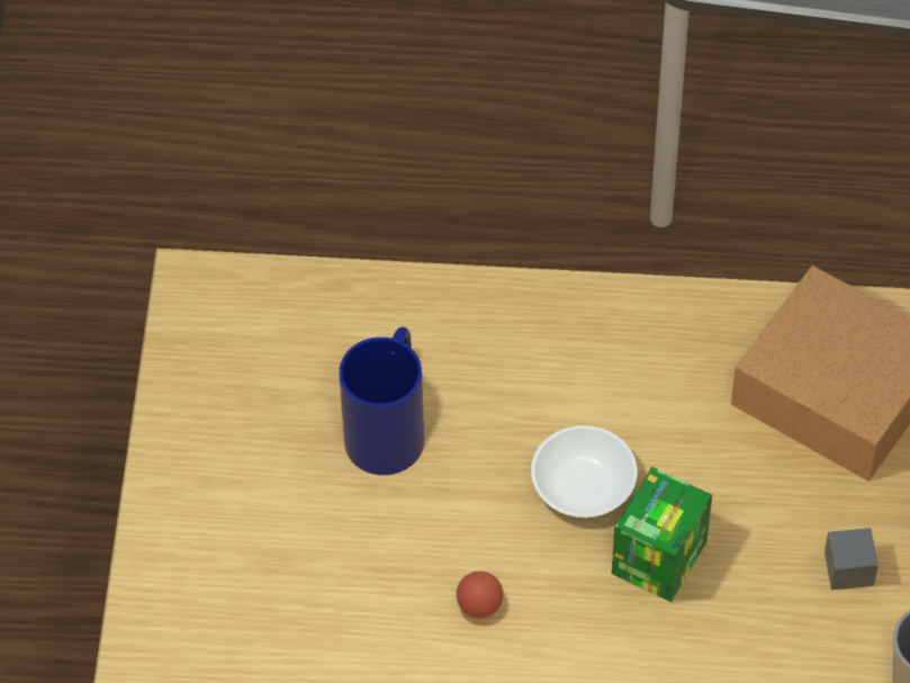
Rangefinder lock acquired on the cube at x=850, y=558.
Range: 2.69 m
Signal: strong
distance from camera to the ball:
2.66 m.
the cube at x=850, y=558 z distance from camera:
2.69 m.
